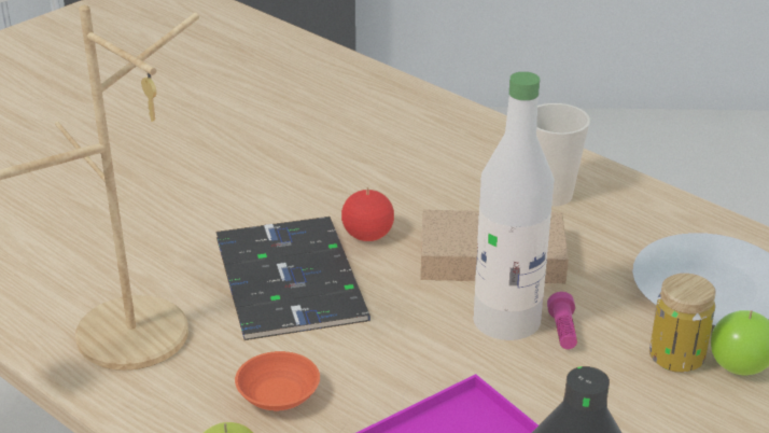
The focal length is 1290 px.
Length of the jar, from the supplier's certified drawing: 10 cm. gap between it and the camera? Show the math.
Real span ≈ 10.0 cm (as stated)
Opposite edges: (675, 370), (691, 274)
Span in pixels = √((691 - 675)² + (370 - 274)²) = 97 px
Depth = focal length × real span / span in pixels = 1290 × 10.0 / 97 = 133.0 cm
